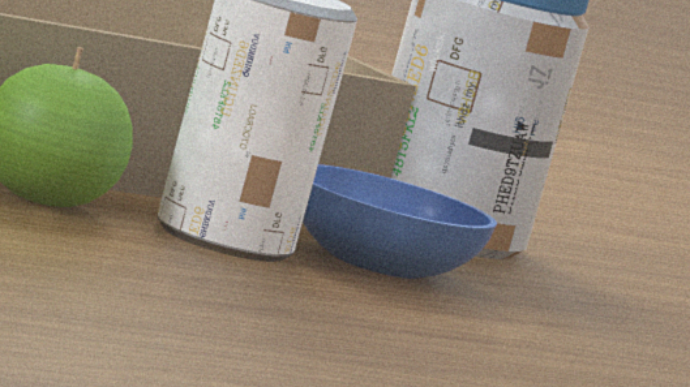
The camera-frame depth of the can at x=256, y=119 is 6.8 feet.
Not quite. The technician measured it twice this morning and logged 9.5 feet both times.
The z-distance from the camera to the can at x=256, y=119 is 9.5 feet.
